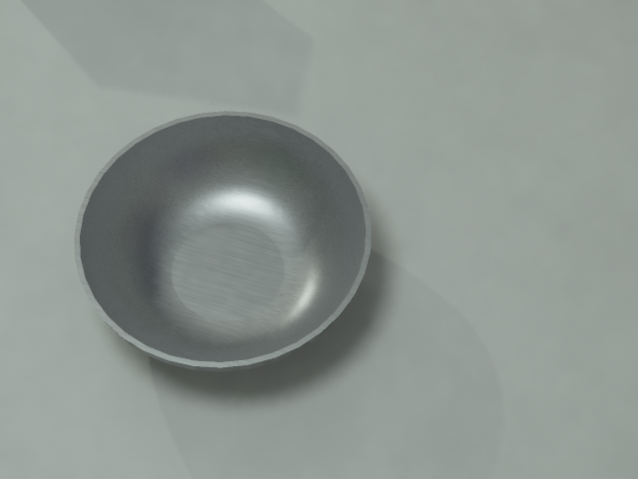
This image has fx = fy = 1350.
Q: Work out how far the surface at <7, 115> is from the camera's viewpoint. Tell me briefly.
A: Estimated at 82.3 centimeters.
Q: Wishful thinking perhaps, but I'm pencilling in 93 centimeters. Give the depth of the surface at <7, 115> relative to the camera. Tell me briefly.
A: 82.3 centimeters from the camera.
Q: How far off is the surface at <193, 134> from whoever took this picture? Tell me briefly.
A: Approximately 77.2 centimeters.
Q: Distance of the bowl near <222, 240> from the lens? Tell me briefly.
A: 77.3 centimeters, roughly.
